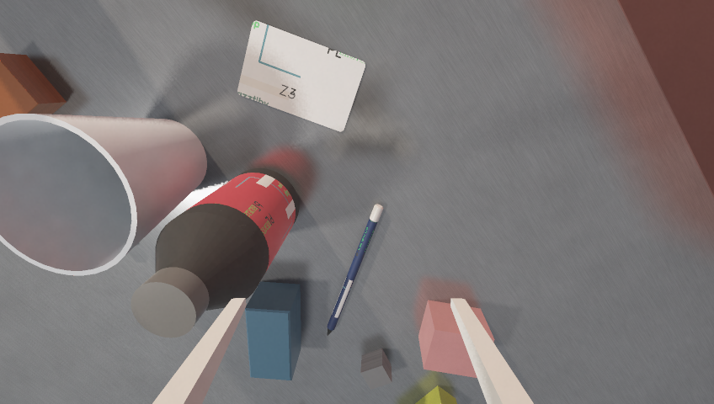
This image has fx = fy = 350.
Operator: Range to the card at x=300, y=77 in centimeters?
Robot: Approximately 25.8 cm
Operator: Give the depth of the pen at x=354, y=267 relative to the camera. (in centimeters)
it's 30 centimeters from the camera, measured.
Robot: 30 cm
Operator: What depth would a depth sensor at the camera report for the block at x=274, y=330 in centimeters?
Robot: Approximately 28.5 cm
